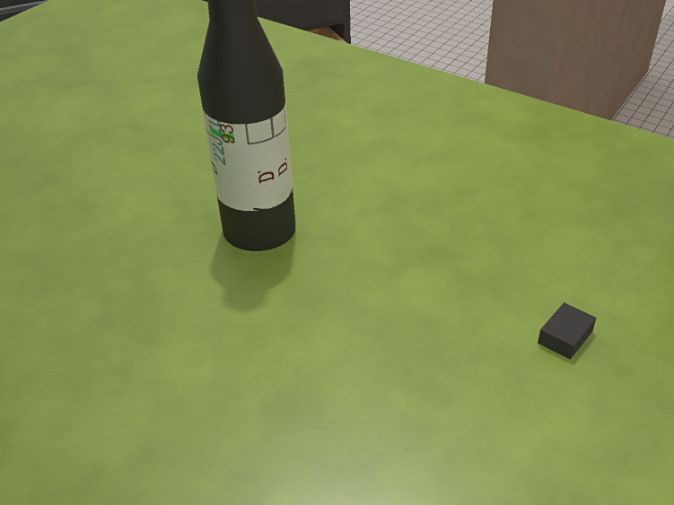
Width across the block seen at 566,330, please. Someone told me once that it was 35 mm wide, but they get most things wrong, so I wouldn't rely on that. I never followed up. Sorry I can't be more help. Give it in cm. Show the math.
Depth ~ 57.3 cm
Edge pixels: (547, 321), (585, 340)
Apparent span = sqrt((585 - 547)**2 + (340 - 321)**2) = 42 px
Focal length ~ 810 px
True span = depth * apparent span / focal length = 57.3 * 42 / 810 = 3.0 cm
